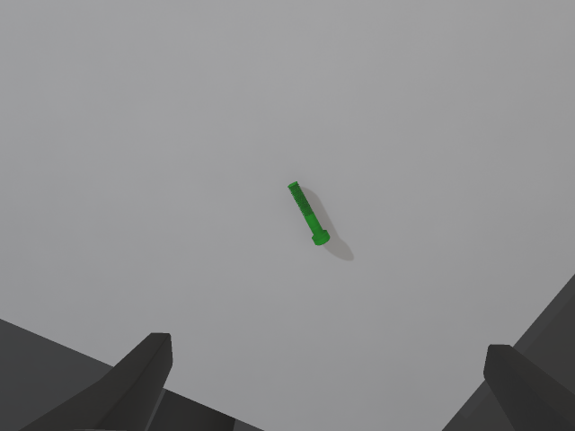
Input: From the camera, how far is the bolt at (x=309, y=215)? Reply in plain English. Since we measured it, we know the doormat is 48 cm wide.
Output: Roughly 20.2 cm.
